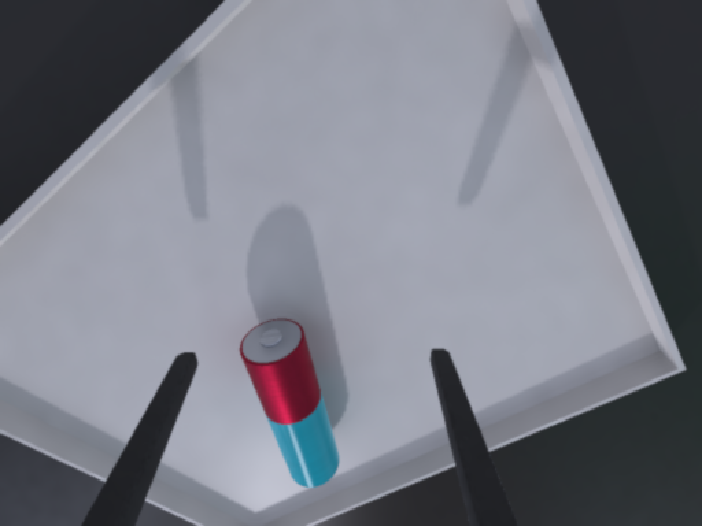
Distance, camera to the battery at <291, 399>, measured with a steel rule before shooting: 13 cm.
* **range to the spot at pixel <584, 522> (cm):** 23.6
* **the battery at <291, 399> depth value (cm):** 13
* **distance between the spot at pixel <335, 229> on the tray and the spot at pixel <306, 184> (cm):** 1.6
